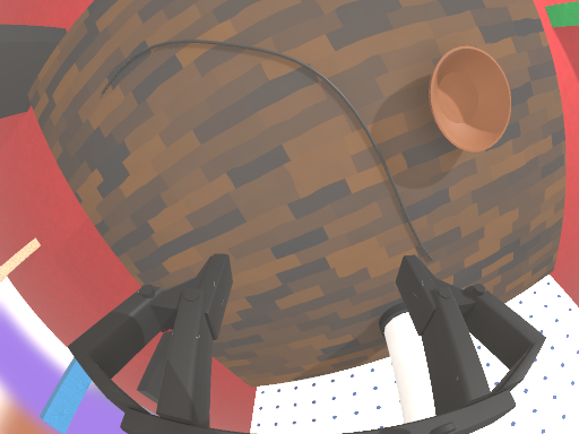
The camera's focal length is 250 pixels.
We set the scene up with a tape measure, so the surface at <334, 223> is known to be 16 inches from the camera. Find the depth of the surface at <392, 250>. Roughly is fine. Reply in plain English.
Depth: 17 inches.
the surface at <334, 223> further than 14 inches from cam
yes
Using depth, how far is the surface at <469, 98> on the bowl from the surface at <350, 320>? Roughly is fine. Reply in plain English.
Straight line: 19 inches.
